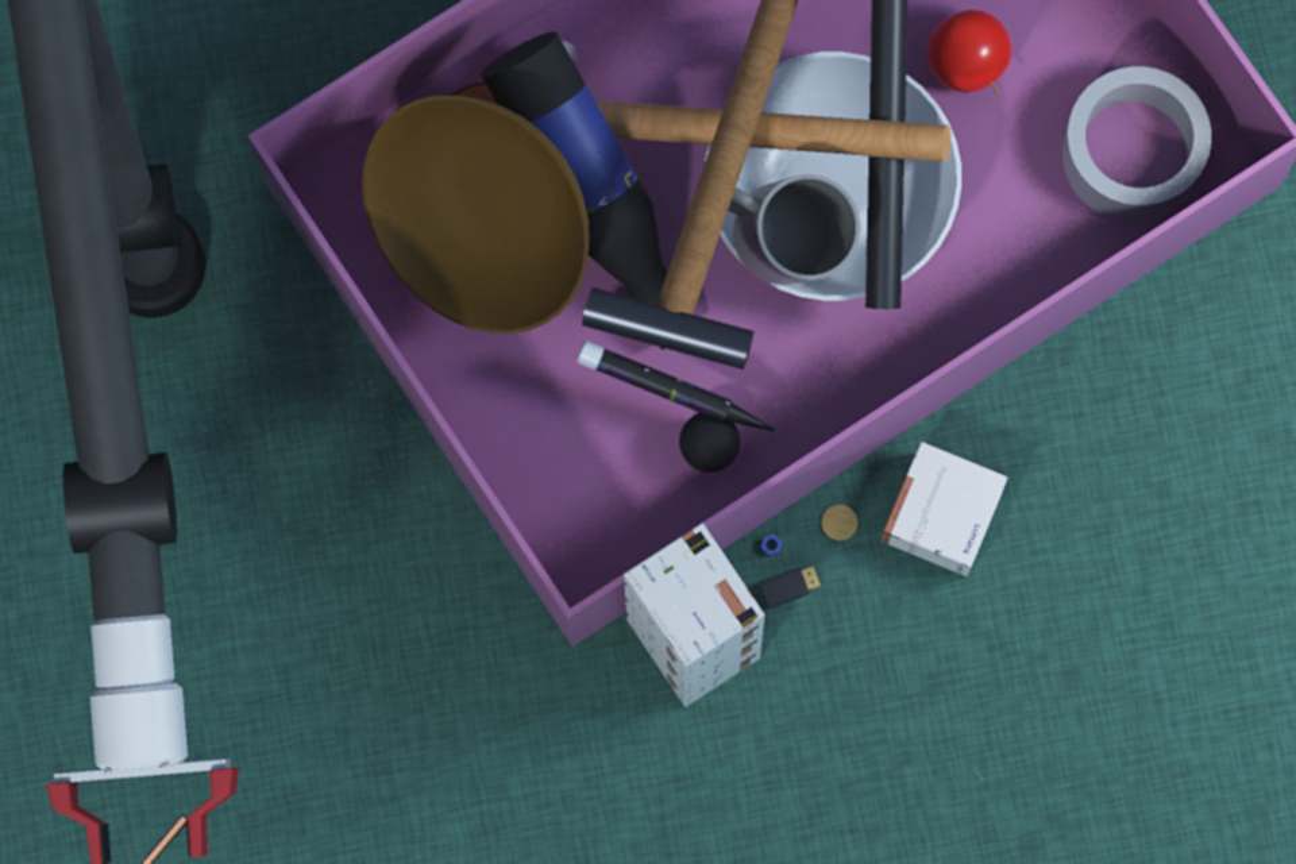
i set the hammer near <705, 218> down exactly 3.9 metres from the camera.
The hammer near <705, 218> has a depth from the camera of 3.9 metres.
